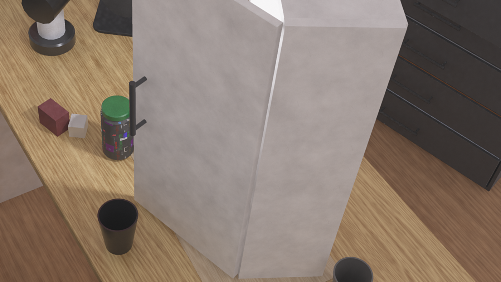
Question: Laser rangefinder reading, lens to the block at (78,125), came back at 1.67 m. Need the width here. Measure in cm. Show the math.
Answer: Depth = 167.0 cm (from the question)
Edges: (68, 124), (87, 126)
Size in the image = √((87 - 68)² + (126 - 124)²) = 19 px
Focal length ≈ 780 px
Physical size = depth × size in the image / focal length = 167.0 × 19 / 780 = 4.1 cm
